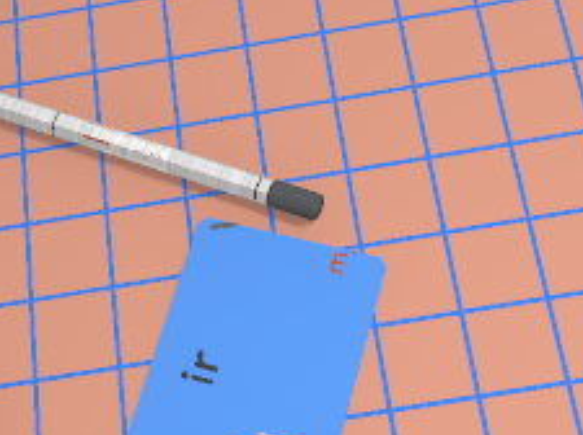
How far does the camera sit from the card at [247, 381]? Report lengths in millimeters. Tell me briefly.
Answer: Approximately 222 mm.
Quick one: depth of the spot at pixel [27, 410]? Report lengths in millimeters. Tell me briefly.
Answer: Maybe 225 mm.
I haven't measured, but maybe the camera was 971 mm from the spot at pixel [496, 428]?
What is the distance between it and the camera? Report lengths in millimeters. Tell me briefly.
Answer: About 212 mm.
